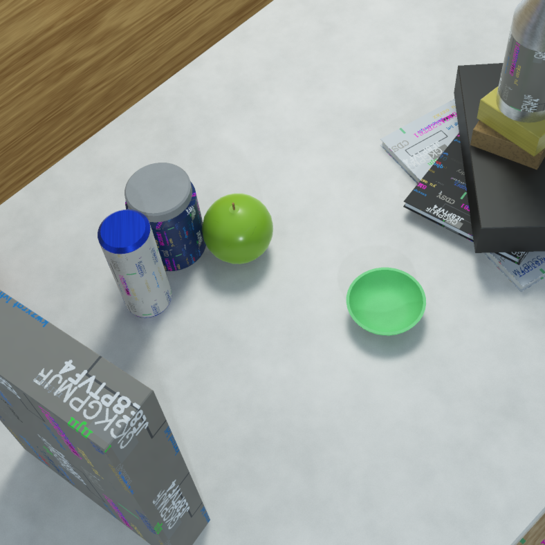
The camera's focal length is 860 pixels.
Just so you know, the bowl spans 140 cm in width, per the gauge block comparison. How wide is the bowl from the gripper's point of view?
Roughly 8 cm. The 140 cm figure must have the wrong number or unit.
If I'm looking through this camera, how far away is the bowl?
90 cm
